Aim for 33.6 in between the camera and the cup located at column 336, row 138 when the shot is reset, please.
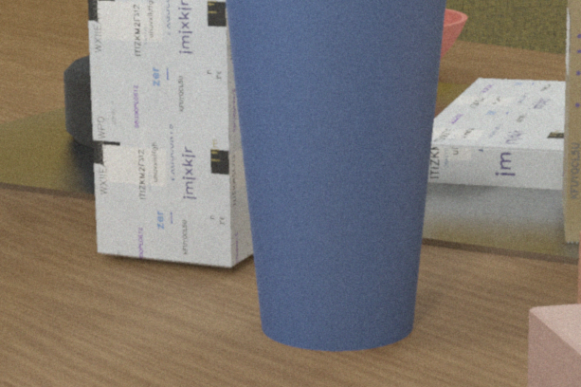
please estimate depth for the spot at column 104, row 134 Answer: 22 in
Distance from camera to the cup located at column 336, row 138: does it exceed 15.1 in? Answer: Yes
